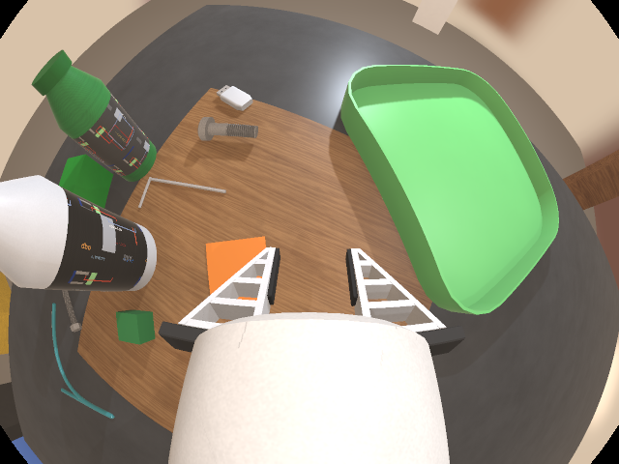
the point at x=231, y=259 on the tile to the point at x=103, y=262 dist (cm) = 9.6
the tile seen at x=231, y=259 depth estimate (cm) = 16.7
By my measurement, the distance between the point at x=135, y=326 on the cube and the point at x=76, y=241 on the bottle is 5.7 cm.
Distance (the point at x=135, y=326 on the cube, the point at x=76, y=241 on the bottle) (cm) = 5.7
